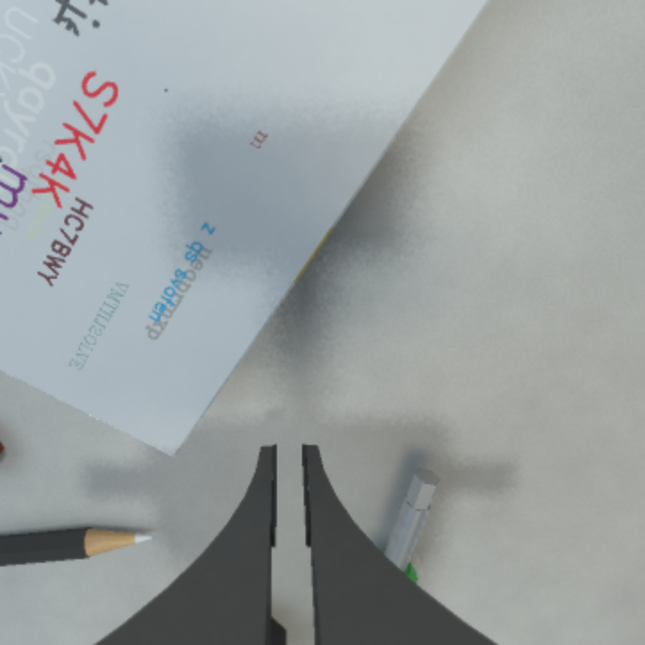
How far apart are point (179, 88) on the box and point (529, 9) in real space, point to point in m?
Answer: roughly 0.083 meters
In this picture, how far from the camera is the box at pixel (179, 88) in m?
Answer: roughly 0.131 meters
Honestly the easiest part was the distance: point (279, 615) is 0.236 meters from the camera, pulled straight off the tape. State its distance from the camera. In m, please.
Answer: 0.236 meters
